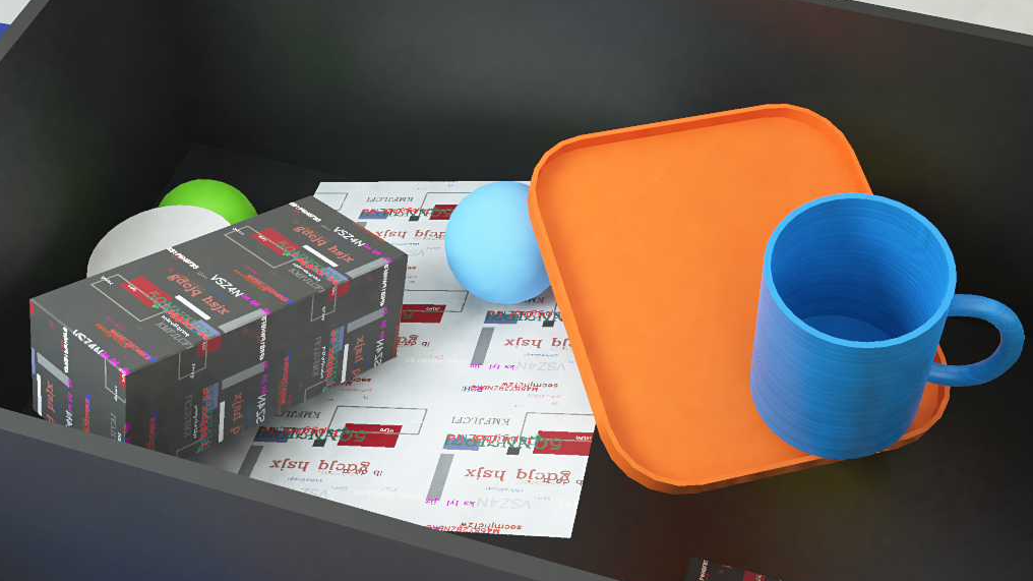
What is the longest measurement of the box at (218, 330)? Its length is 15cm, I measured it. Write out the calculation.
Physical size = 15.0 cm (given)
There's nothing to calculate: the length is 15.0 cm.
